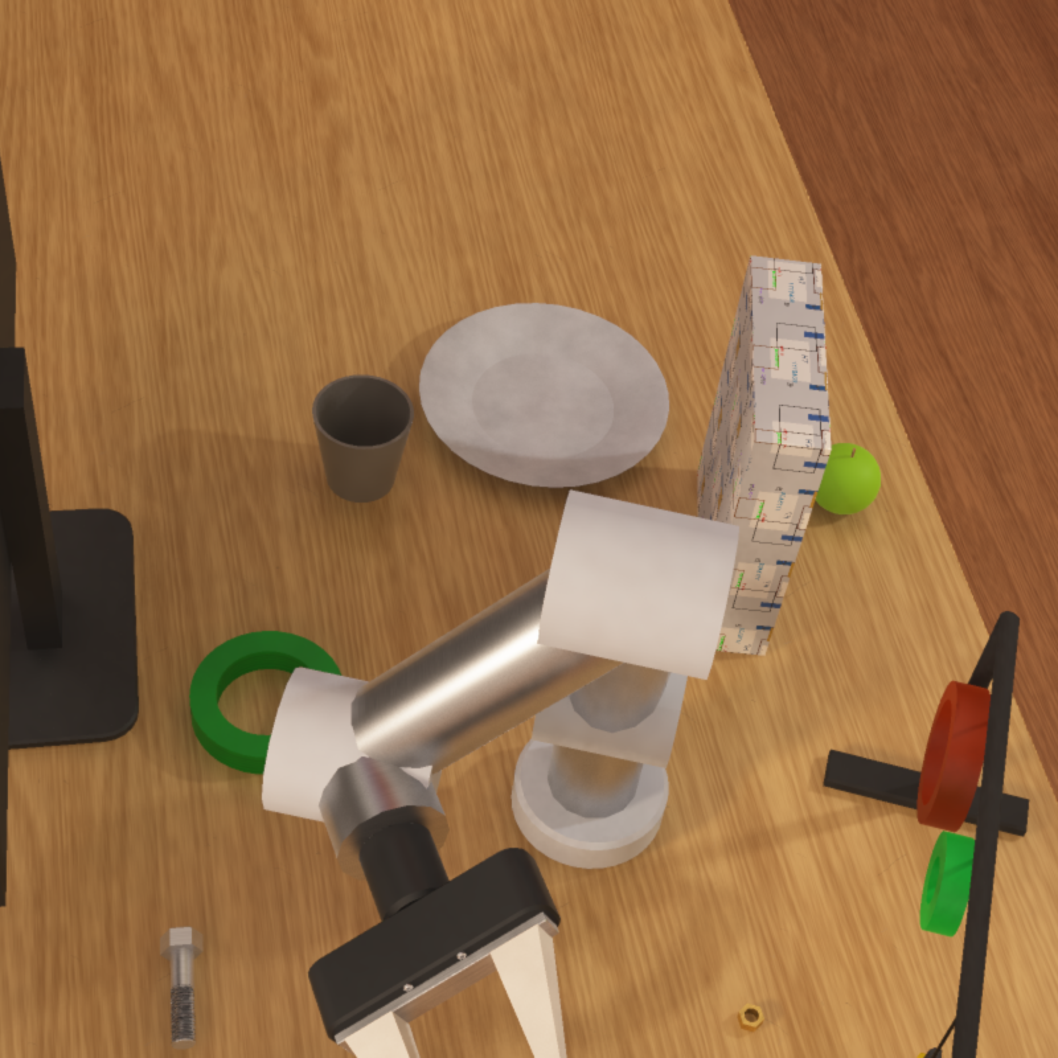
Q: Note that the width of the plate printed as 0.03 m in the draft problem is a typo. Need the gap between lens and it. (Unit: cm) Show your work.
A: Physical size ~ 21.9 cm
Opposite edges: (421, 370), (666, 419)
Size in the image = sqrt((666 - 421)**2 + (419 - 370)**2) = 250 px
Focal length ~ 1920 px
Distance from the camera = focal length * physical size / size in the image = 1920 * 21.9 / 250 = 168.2 cm
